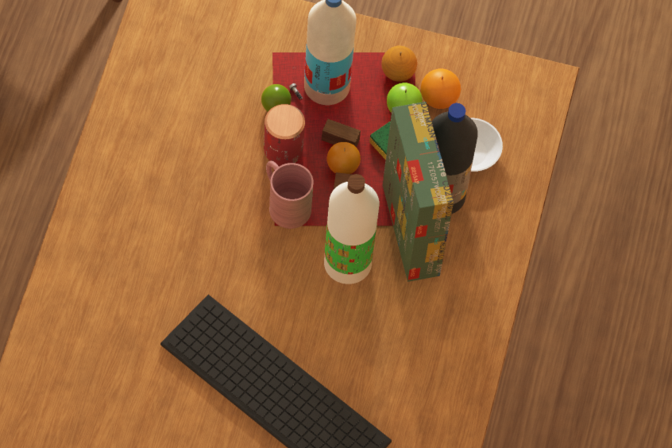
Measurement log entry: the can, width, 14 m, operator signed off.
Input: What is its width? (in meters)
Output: It looks closer to 0.07 m, so I'd double-check that 14 m.
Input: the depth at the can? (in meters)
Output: 4.41 m
